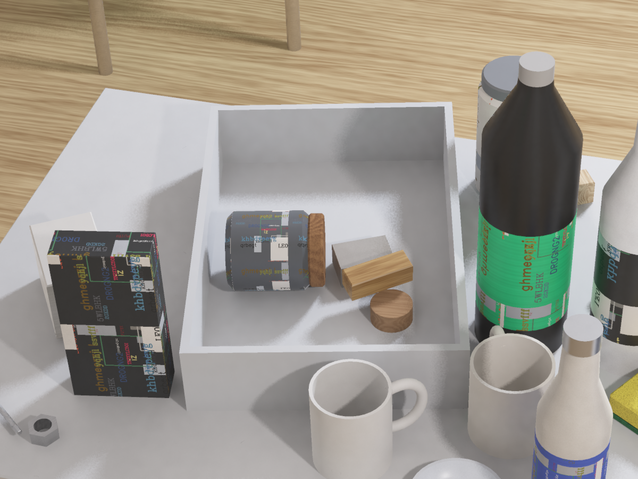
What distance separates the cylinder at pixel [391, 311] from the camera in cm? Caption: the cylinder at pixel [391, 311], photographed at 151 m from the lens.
That 151 m doesn't fit this picture. I'd estimate 151 centimetres.
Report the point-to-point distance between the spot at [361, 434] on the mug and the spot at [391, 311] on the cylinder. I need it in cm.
roughly 20 centimetres
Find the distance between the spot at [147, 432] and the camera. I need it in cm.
roughly 143 centimetres
